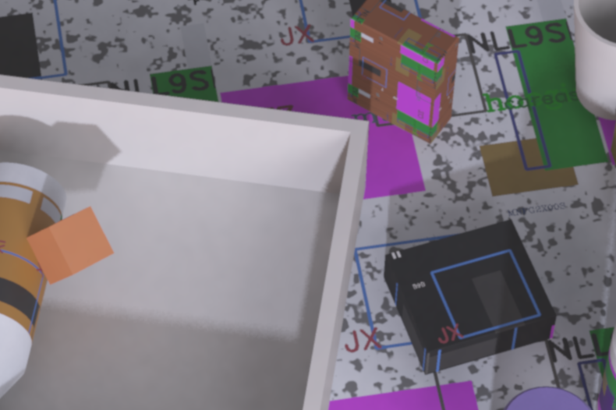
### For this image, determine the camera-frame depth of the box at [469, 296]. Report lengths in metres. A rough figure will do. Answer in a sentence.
The box at [469, 296] sits about 1.5 meters away.

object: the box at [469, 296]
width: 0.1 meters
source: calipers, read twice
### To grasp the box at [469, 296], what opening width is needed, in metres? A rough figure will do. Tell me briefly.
0.1 meters

